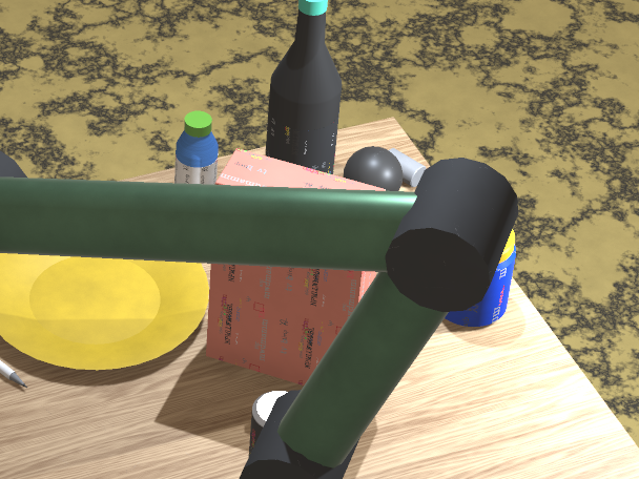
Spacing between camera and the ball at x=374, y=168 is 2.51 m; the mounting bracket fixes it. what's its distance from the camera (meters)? 2.51
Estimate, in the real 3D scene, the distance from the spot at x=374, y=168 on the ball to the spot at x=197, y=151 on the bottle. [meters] 0.2
